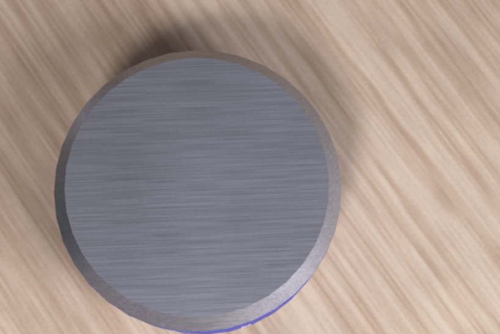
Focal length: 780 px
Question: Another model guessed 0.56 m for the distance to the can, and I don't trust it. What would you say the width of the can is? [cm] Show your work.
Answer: Depth ≈ 22.8 cm
Edges: (65, 138), (329, 244)
Apparent span = √((329 - 65)² + (244 - 138)²) = 284 px
True span = depth × apparent span / focal length = 22.8 × 284 / 780 = 8.3 cm
